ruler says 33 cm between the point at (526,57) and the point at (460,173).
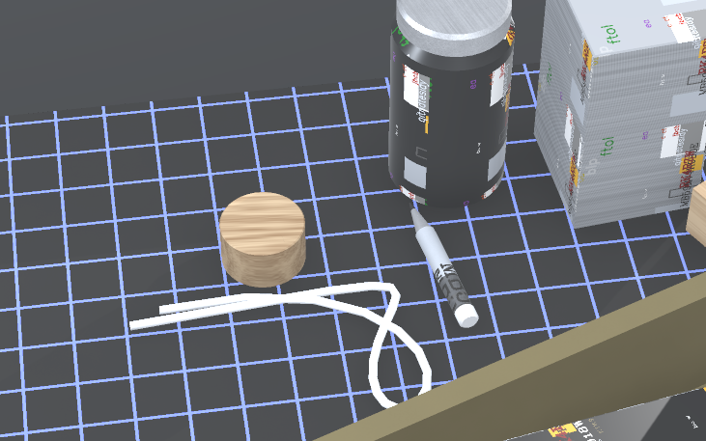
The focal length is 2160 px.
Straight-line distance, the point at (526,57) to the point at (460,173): 33 cm.
